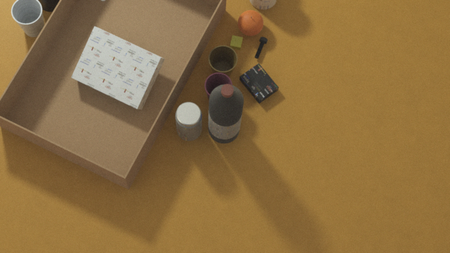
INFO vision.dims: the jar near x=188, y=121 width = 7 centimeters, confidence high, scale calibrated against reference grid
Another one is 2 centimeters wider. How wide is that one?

9 centimeters

